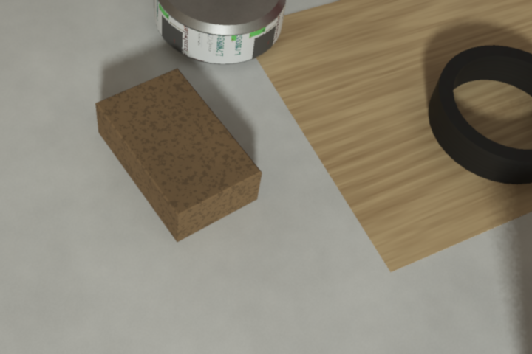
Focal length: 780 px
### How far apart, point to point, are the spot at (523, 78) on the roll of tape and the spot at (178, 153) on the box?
24.3cm

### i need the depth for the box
Roughly 42.8cm from the viewpoint.

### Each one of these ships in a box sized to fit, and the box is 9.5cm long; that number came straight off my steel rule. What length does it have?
9.5cm.

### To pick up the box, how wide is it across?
6.2cm

